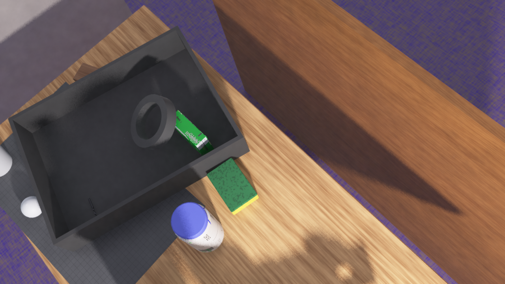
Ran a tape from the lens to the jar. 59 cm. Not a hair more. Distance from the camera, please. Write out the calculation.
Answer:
Distance: about 59.0 cm (given)
So the depth is 59.0 cm.
